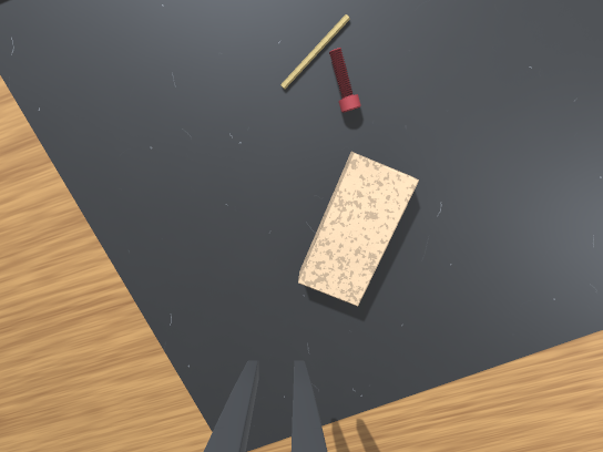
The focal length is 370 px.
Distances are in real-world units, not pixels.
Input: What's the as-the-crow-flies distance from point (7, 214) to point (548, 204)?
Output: It's about 372 mm.
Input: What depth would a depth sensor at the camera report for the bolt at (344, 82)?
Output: Estimated at 218 mm.
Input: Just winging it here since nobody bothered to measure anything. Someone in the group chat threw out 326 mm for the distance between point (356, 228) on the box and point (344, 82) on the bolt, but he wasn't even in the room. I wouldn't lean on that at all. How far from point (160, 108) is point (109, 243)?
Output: They're about 103 mm apart.
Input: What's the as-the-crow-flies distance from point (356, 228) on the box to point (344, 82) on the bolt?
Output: Close to 89 mm.
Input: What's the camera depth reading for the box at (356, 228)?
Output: Depth: 228 mm.
